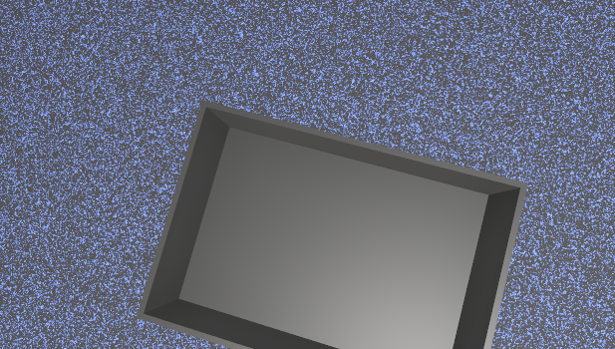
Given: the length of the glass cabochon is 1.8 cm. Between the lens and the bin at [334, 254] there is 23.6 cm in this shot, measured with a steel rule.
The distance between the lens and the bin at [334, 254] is 23.6 cm.
